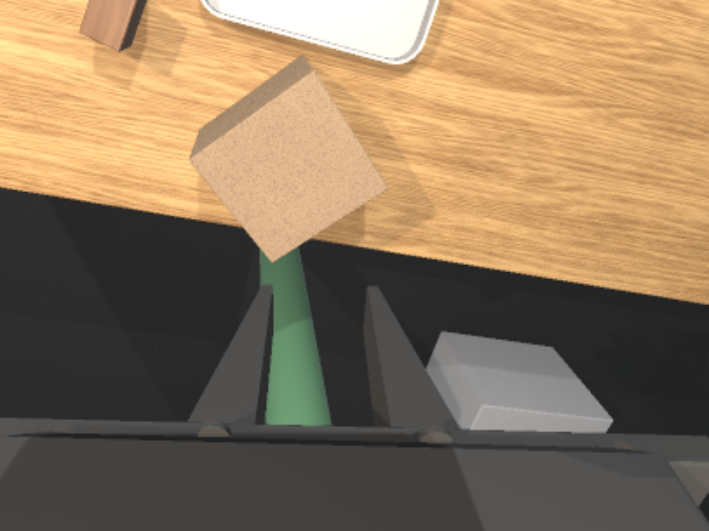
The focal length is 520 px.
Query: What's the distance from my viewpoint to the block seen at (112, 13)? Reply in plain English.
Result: The block seen at (112, 13) is at a depth of 35.8 centimeters.
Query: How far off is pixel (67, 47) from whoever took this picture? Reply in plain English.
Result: In camera coordinates, pixel (67, 47) has a depth of 40.2 centimeters.
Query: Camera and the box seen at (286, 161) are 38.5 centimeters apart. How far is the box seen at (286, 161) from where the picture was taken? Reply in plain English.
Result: The box seen at (286, 161) sits 38.5 centimeters from the camera.
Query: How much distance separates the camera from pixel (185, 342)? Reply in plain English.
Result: Seen from the camera, pixel (185, 342) lies at a depth of 157.2 centimeters.
